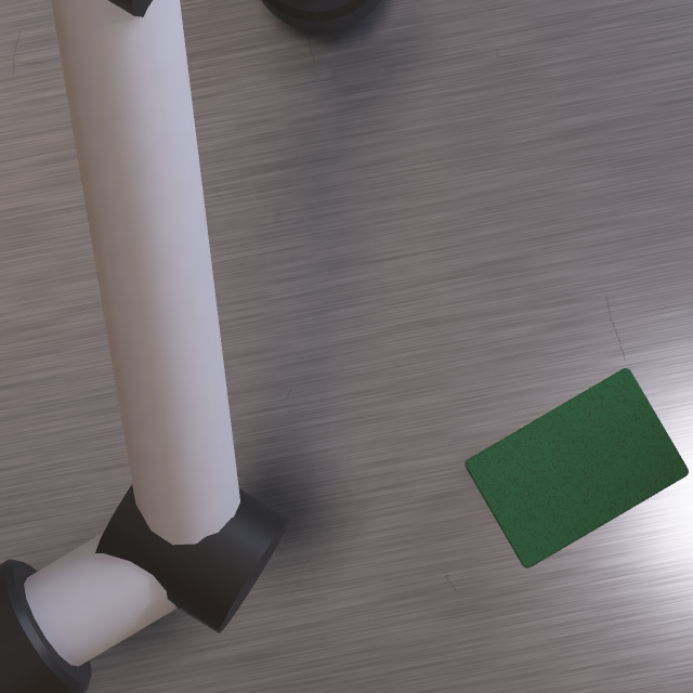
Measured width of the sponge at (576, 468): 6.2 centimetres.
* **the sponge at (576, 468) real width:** 6.2 centimetres
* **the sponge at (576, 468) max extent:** 9.6 centimetres
